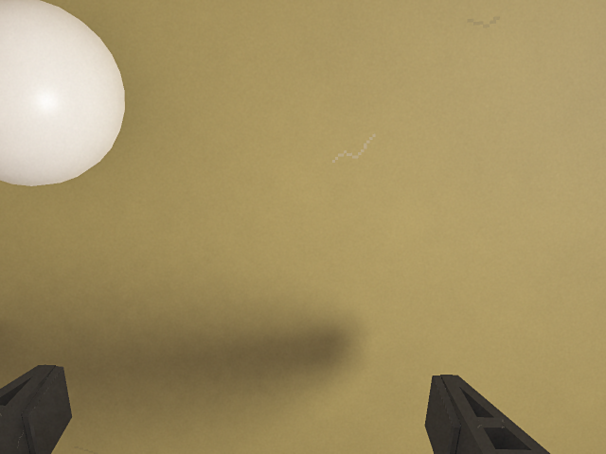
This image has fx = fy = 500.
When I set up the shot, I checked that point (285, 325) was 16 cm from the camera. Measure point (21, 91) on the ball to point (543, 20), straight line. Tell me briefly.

Straight line: 12.1 cm.

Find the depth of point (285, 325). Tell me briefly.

16 cm.

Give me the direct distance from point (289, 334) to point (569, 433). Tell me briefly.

10.5 cm

